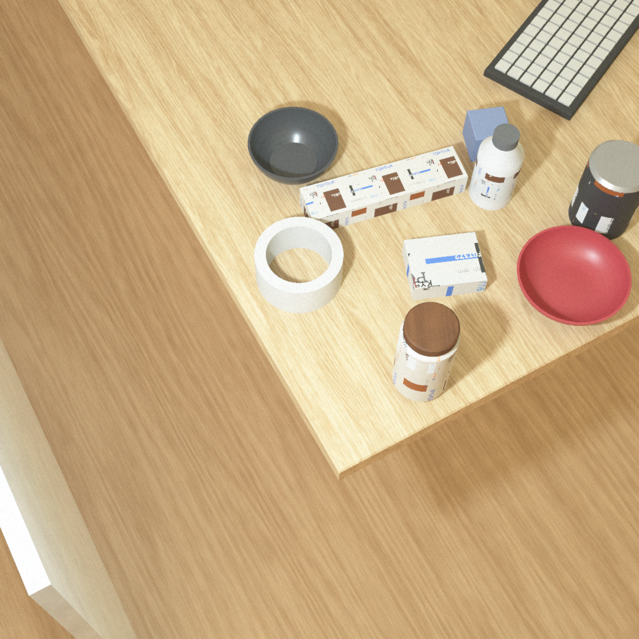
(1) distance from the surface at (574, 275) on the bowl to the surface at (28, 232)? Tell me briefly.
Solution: 125 cm or so.
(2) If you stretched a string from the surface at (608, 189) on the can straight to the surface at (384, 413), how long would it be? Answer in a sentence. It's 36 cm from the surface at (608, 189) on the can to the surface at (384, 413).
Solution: It's 36 cm.
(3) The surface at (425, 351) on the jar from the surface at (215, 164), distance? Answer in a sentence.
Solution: I get 42 cm.
